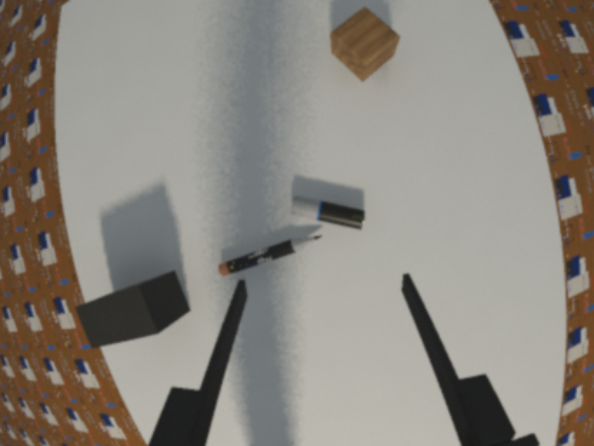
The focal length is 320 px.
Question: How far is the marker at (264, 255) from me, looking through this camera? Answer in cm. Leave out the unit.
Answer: 29.3

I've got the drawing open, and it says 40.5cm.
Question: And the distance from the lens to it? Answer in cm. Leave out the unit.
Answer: 40.5

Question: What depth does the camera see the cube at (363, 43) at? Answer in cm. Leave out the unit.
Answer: 32.8

